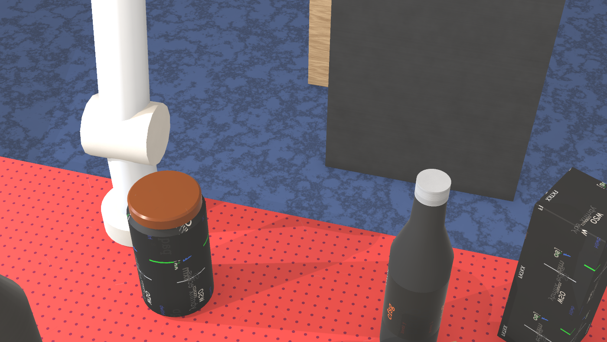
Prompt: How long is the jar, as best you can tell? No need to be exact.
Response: around 6 inches

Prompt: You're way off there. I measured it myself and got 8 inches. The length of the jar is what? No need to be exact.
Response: 8 inches

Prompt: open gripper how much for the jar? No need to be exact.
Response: around 4 inches

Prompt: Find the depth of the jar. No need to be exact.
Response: around 39 inches

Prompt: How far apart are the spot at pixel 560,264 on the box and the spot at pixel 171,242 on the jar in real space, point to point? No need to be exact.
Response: around 18 inches

